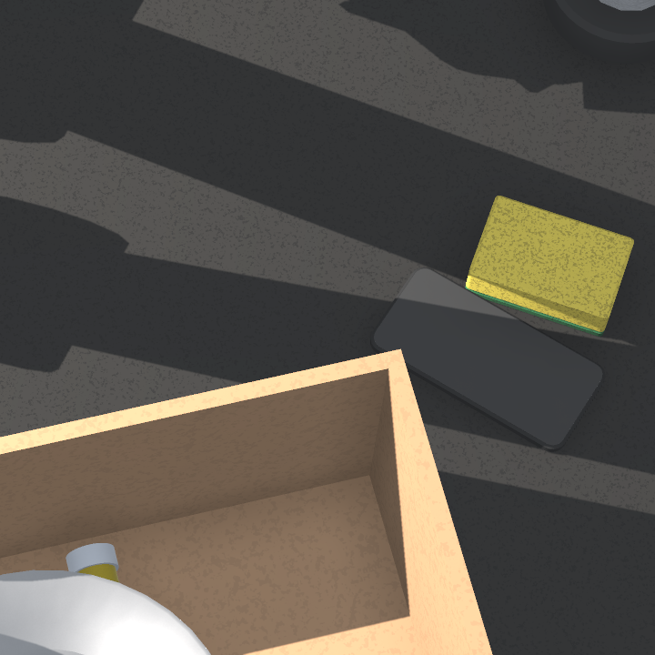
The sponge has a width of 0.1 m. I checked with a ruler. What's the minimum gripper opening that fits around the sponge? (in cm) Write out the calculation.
Physical span ~ 10.0 cm (from the question)
No estimate is needed, so the answer is 10.0 cm.
